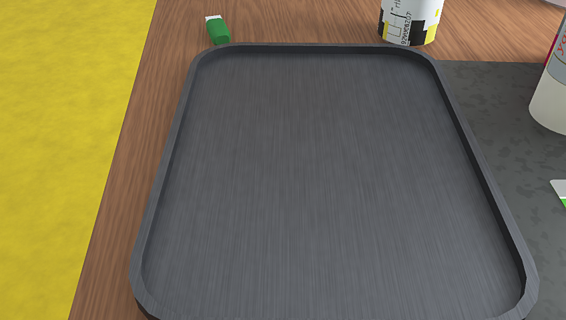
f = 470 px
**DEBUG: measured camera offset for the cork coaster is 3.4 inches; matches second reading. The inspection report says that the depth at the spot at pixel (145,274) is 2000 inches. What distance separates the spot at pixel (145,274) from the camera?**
Roughly 10.7 inches. The 2000 inches figure must have the wrong number or unit.

